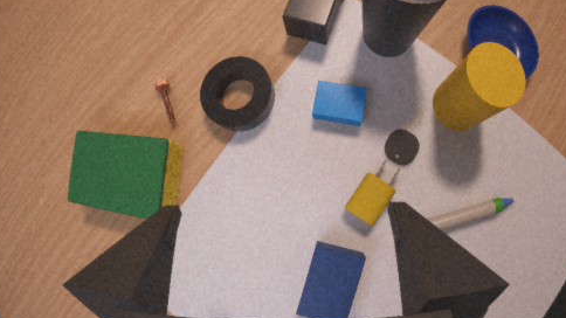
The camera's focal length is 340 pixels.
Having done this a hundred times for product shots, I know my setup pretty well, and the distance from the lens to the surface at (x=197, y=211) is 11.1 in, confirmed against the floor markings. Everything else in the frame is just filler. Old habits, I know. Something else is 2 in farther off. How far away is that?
That comes to 13.1 in.
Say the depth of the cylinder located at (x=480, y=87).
It's 7.3 in away.
